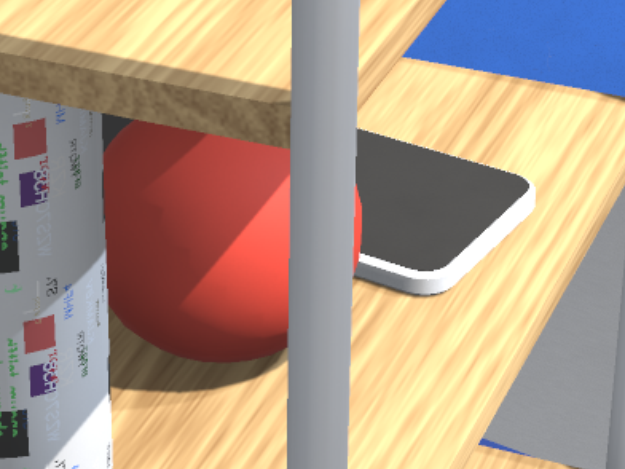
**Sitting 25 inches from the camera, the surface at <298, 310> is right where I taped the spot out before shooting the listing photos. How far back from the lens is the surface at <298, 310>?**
25 inches

